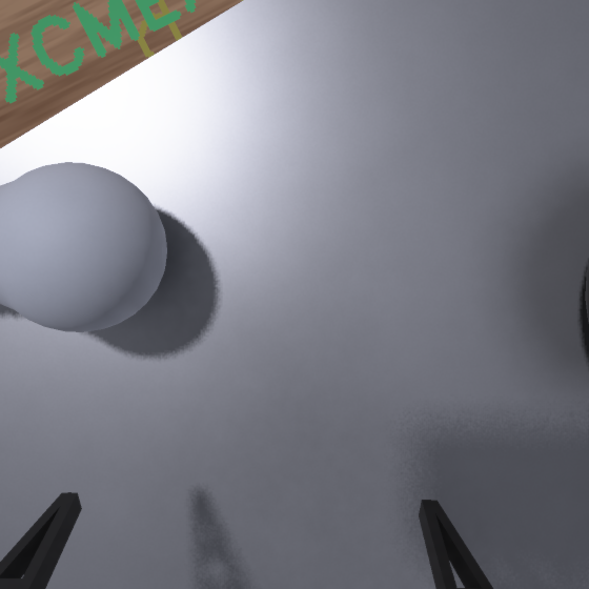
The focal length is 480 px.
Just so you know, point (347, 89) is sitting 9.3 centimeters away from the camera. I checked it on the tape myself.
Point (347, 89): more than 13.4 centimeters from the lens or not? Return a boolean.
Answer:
false
